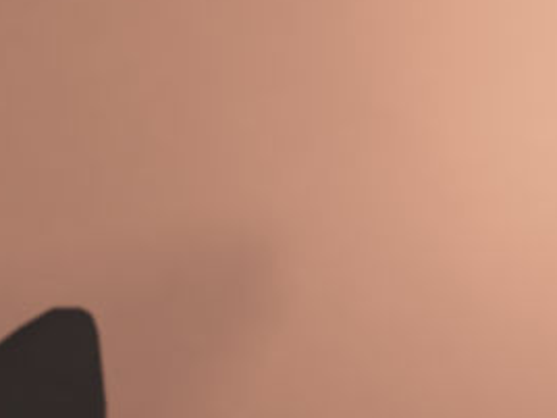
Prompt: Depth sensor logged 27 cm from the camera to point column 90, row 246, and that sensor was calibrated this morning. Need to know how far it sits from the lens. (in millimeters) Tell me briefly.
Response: Point column 90, row 246 sits 270 millimetres from the camera.

